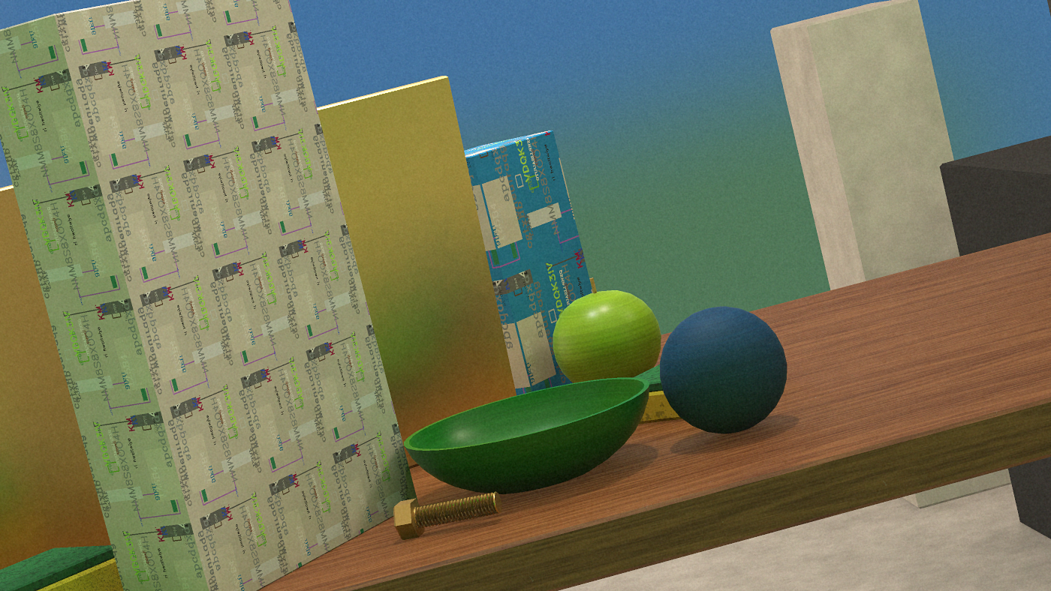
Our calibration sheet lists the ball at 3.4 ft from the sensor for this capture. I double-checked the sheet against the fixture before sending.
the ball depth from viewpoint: 3.4 ft
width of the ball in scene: 0.2 ft
